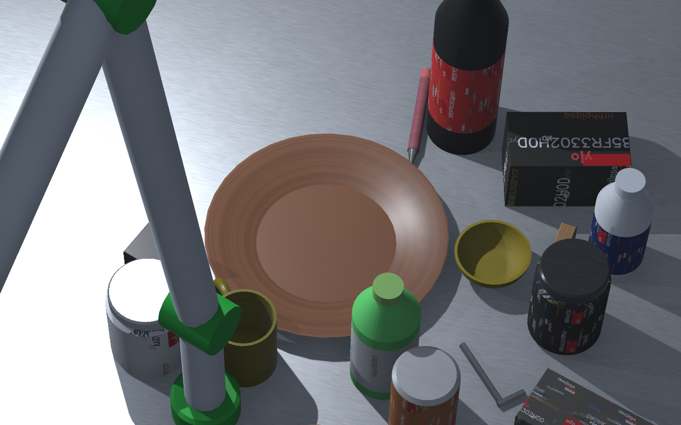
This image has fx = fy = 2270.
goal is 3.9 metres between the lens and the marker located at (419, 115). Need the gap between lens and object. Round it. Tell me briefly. That's 2.5 metres.
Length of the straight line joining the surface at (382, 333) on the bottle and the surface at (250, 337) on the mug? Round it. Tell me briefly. About 0.2 metres.
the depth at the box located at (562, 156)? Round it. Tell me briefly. Roughly 2.4 metres from the viewpoint.
